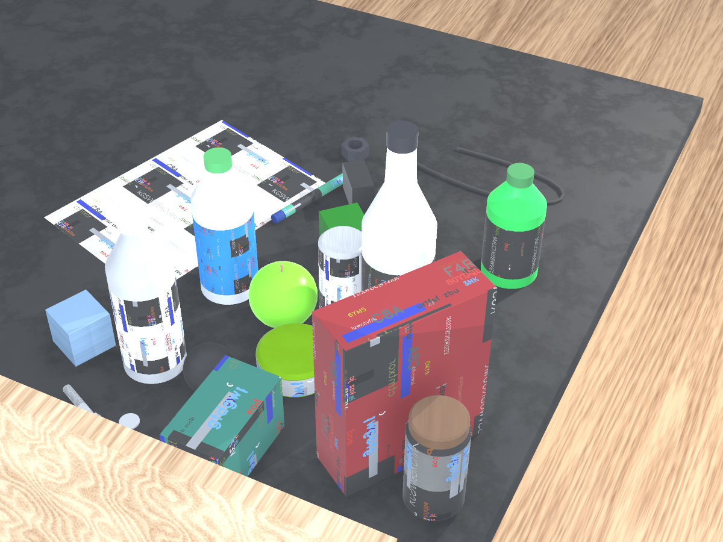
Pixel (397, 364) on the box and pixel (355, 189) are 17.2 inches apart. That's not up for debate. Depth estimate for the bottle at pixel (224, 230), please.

50.6 inches

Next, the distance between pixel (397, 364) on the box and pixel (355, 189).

17.2 inches

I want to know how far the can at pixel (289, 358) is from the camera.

49.2 inches

